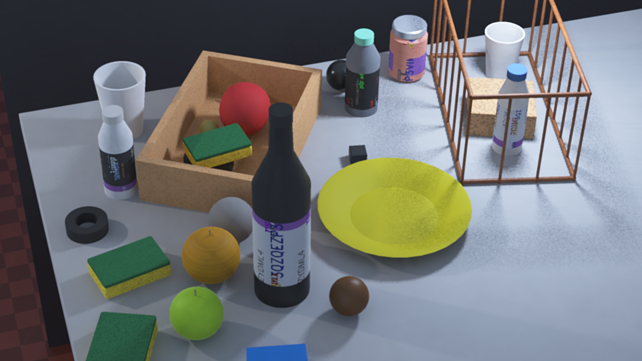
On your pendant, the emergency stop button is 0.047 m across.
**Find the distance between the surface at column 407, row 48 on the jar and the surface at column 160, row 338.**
0.69 m.

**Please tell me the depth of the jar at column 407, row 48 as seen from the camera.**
2.04 m.

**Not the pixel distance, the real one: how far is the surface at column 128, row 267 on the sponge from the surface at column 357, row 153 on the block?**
0.41 m.

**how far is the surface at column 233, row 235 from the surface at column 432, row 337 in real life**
0.31 m.

